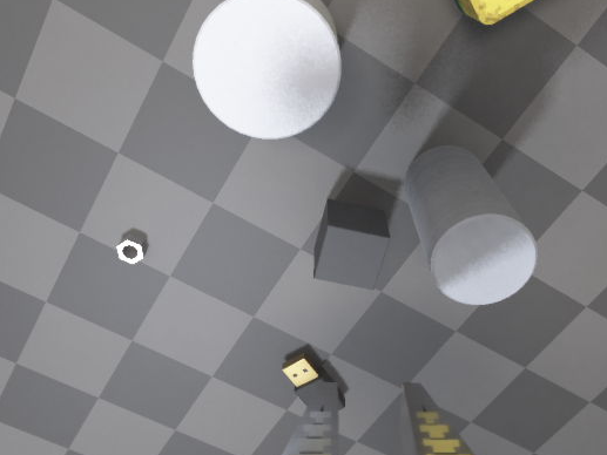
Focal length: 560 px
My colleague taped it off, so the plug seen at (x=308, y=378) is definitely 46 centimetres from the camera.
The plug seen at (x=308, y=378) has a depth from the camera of 46 centimetres.
